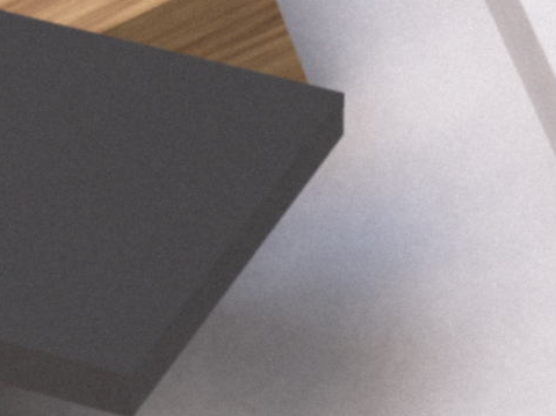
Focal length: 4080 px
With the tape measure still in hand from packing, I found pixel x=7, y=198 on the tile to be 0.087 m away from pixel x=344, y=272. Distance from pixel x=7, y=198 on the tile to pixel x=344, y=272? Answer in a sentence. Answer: The Euclidean distance from pixel x=7, y=198 on the tile to pixel x=344, y=272 measures 0.087 m.
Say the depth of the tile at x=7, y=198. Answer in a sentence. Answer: Along the camera's viewing axis, the tile at x=7, y=198 is 0.681 m out.
